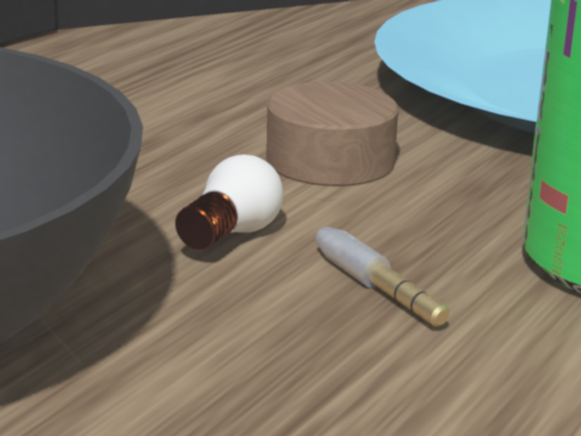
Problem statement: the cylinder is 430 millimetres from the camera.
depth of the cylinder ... 430 millimetres
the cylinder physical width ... 44 millimetres
